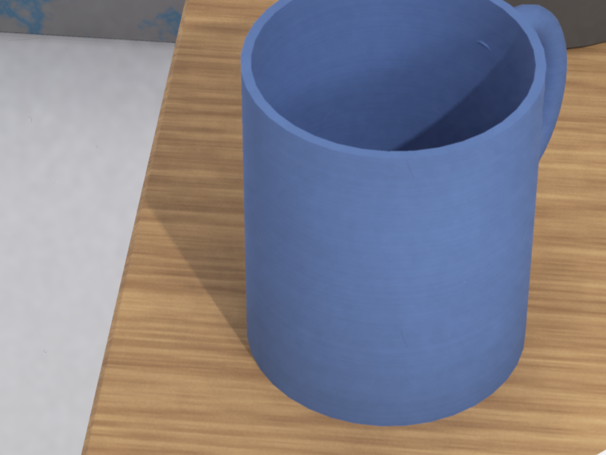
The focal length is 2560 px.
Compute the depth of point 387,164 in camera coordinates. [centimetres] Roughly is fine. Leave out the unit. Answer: 70
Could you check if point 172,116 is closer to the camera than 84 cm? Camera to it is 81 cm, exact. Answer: Yes
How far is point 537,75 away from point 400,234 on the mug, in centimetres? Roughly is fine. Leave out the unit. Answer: 6
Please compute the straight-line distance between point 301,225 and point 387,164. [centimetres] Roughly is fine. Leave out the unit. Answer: 4
